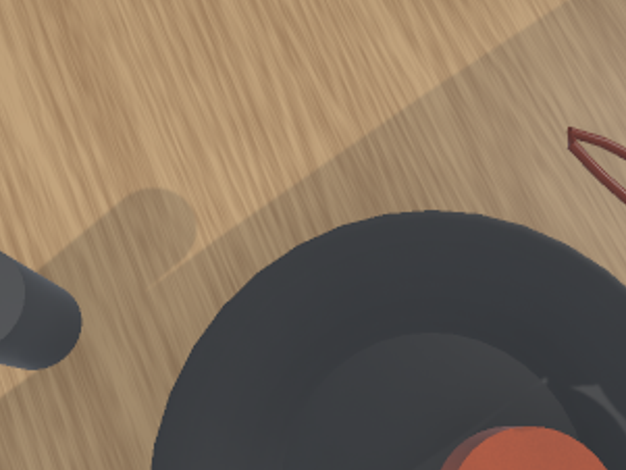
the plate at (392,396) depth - 220 millimeters
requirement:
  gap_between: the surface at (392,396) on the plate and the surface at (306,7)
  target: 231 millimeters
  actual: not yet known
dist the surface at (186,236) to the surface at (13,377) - 72 millimeters
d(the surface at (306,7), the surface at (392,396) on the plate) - 149 millimeters
